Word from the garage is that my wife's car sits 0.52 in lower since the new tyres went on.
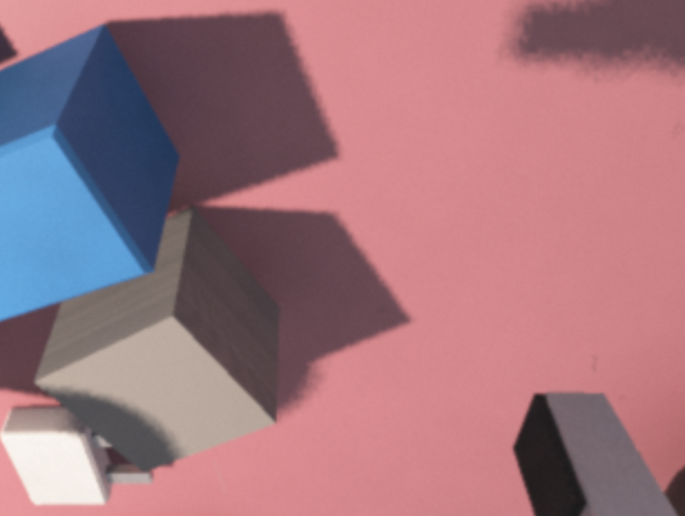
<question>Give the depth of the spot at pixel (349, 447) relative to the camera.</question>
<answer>around 11 in</answer>
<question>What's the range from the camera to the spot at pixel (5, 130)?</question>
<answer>around 5.7 in</answer>
